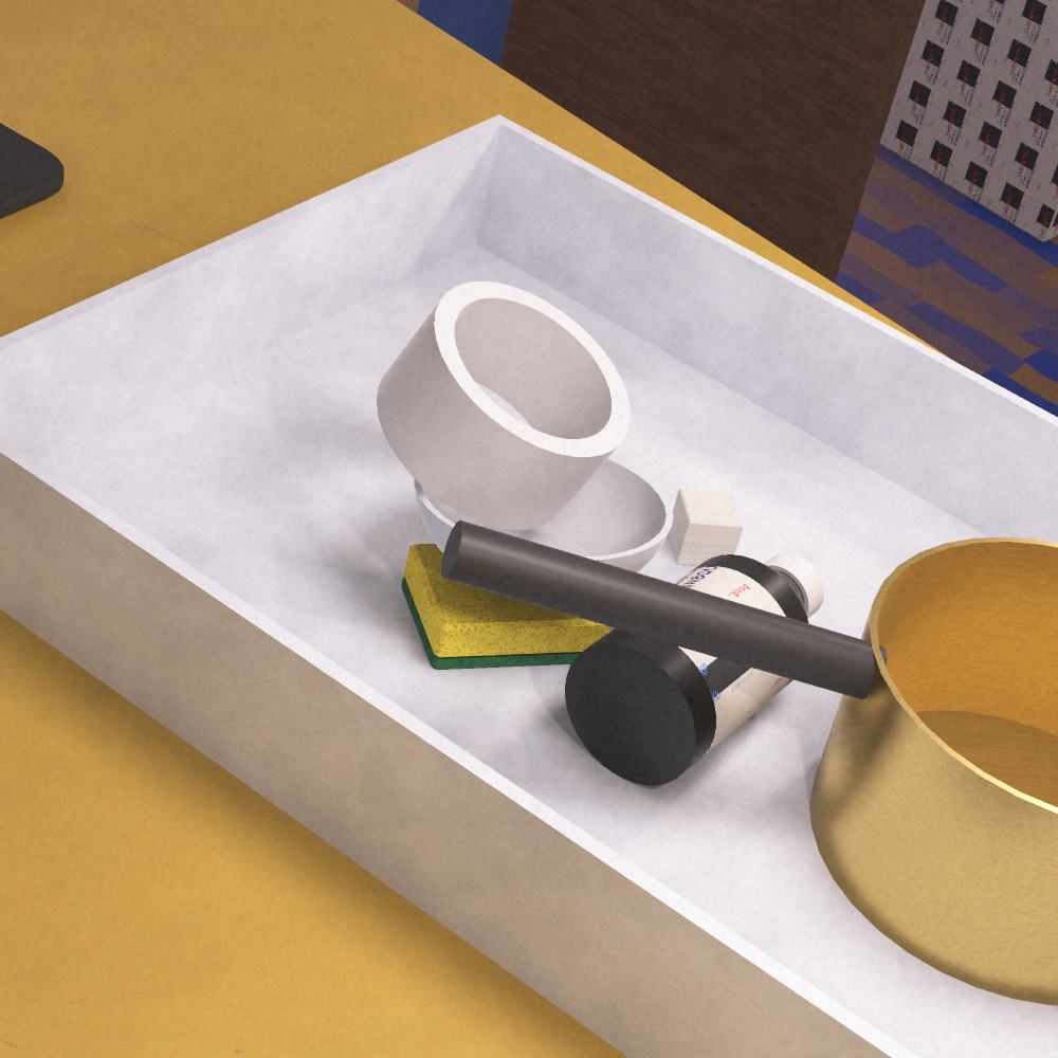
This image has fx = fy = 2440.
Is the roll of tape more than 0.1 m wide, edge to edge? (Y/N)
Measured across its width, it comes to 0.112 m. Y.
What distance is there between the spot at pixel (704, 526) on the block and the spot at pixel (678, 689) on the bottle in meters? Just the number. 0.195
